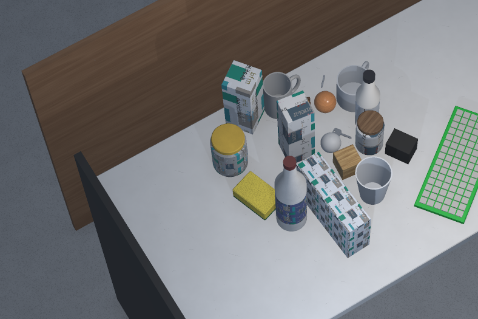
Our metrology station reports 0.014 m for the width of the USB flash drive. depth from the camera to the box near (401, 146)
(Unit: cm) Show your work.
True span: about 7.3 cm
Edges: (388, 140), (414, 152)
Apparent span = sqrt((414 - 388)^2 + (152 - 140)^2) = 29 px
Focal length: about 1550 px
Distance from the camera = focal length * true span / apparent span = 1550 * 7.3 / 29 = 390.2 cm
